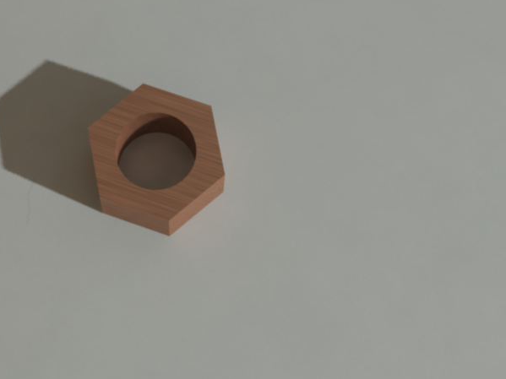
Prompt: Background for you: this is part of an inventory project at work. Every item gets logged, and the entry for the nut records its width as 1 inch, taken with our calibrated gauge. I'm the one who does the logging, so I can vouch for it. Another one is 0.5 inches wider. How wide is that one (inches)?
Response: That would be 1.5 inches.

